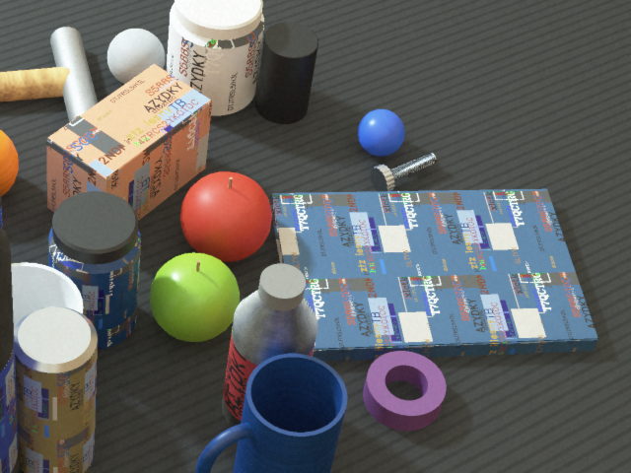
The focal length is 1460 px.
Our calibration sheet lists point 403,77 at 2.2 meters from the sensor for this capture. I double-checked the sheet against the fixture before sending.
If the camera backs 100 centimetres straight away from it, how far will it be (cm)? Going by the figure you gave, it's 320 centimetres.
